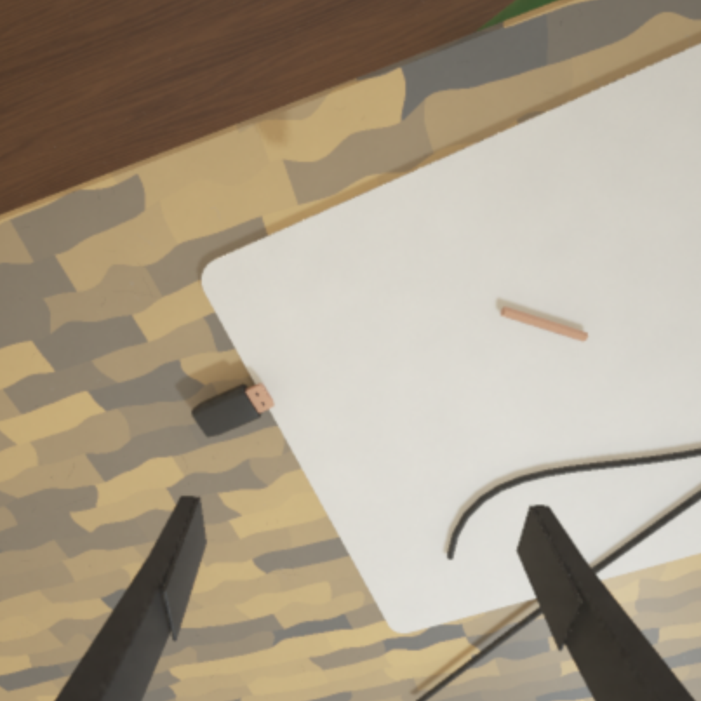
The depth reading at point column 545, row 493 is 0.272 meters.
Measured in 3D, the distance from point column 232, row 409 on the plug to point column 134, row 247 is 0.088 meters.
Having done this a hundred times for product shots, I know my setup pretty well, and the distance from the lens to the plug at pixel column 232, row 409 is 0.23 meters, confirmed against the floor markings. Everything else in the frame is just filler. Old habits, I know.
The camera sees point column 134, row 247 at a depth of 0.209 meters.
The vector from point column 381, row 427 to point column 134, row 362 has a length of 0.133 meters.
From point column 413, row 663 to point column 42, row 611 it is 0.265 meters.
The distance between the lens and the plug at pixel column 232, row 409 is 0.23 meters.
